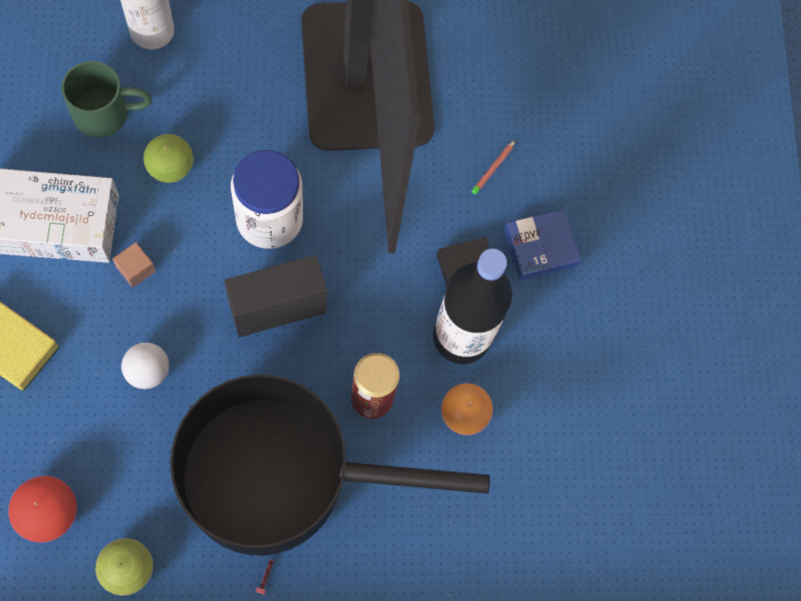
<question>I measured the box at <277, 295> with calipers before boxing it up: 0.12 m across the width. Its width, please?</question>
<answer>0.12 m</answer>
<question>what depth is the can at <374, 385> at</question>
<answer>Approx. 1.53 m</answer>
